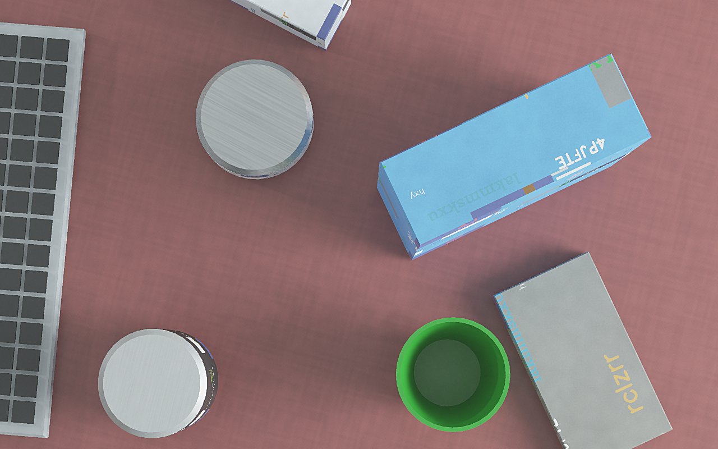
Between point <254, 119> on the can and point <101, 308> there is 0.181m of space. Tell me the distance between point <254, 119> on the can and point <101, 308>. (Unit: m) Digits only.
0.181
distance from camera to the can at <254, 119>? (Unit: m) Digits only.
1.344
